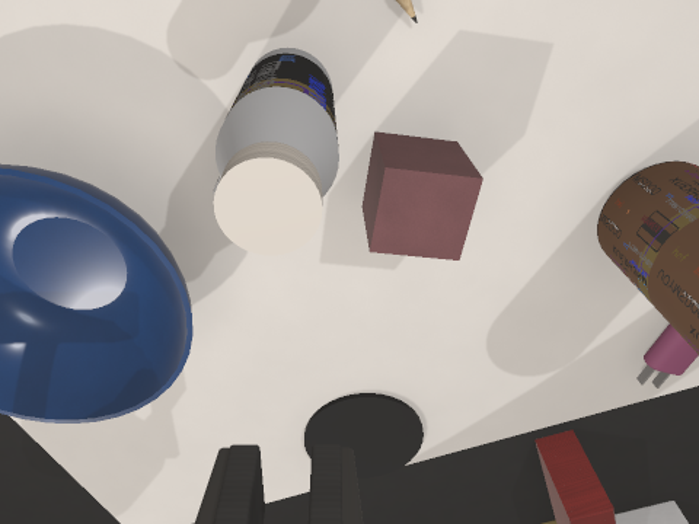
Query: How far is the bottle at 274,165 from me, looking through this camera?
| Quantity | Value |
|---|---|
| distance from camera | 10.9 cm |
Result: 10.9 cm
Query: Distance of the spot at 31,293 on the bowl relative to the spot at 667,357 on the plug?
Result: 31.1 cm
